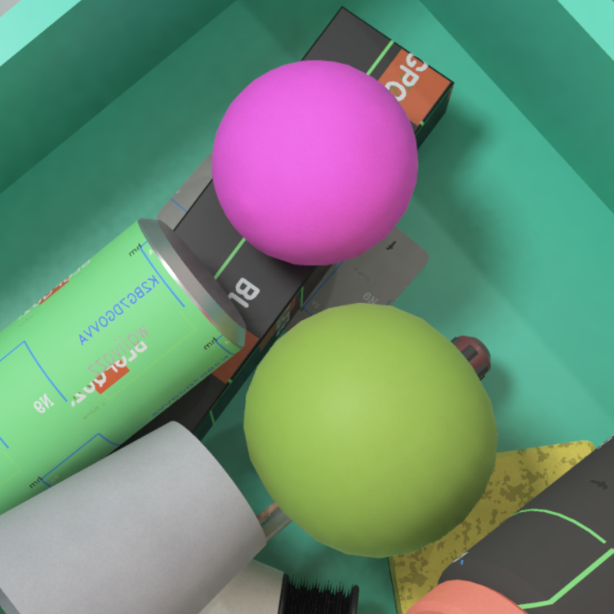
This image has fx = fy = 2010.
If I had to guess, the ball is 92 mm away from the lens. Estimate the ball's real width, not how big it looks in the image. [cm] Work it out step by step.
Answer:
Distance from the camera ≈ 64.1 cm
Endpoints: (212, 162), (417, 162)
Size in the image = 417 − 212 = 205 px
Actual size = distance from the camera × size in the image ÷ focal length = 64.1 × 205 ÷ 2010 = 6.5 cm
